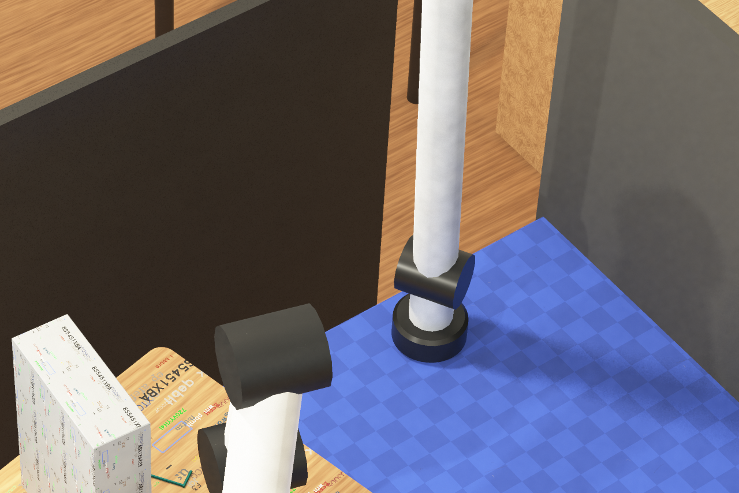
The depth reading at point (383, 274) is 4.18 meters.
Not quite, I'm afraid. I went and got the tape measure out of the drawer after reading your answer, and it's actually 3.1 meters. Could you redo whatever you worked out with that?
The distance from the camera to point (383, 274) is 3.1 meters.
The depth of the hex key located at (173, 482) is 2.22 meters.
